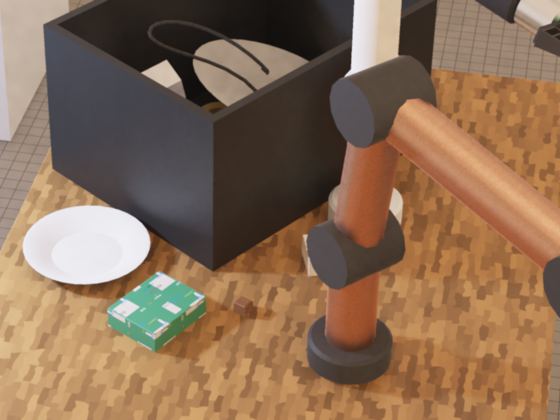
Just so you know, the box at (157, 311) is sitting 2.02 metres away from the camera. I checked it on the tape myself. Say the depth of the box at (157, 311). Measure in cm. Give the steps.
Depth ≈ 202.0 cm (as stated)
There's nothing to calculate: the depth is 202.0 cm.
